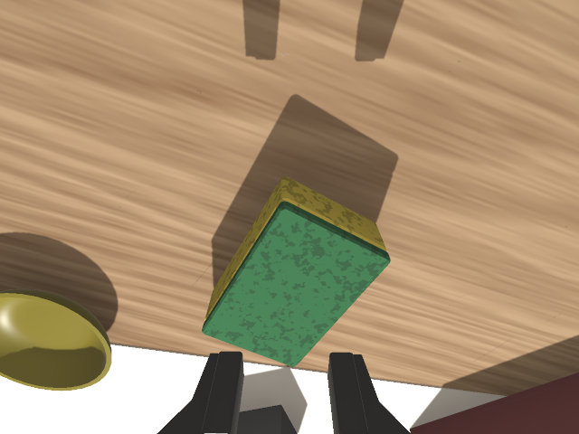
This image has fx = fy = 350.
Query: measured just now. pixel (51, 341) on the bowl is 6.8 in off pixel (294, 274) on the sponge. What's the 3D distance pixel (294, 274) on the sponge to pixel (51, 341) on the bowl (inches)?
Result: 6.8 in
